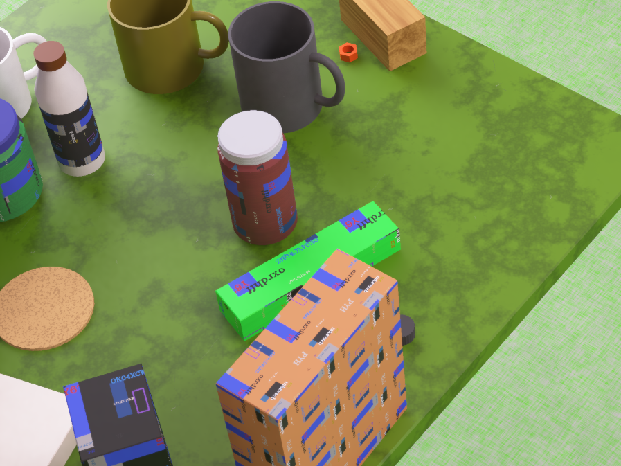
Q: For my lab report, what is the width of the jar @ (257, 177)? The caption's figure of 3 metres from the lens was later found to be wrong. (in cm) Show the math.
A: Distance from the camera: about 150.9 cm
Opposite edges: (223, 183), (290, 172)
Span in the image = sqrt((290 - 223)^2 + (183 - 172)^2) = 68 px
Focal length: about 1550 px
Physical span = distance from the camera * span in the image / focal length = 150.9 * 68 / 1550 = 6.6 cm
